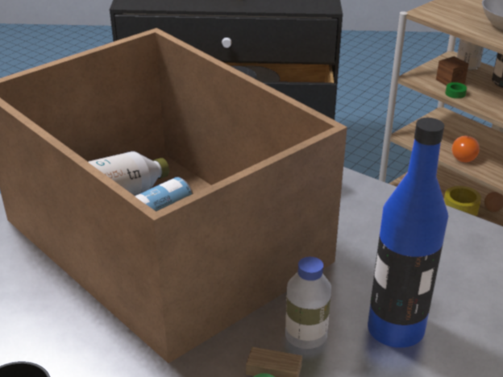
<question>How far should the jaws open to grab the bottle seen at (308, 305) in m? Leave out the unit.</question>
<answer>0.053</answer>
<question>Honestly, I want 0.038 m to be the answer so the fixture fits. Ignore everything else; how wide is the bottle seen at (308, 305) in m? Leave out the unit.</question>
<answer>0.053</answer>
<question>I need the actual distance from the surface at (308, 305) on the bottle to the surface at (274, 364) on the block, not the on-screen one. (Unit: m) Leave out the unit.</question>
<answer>0.082</answer>
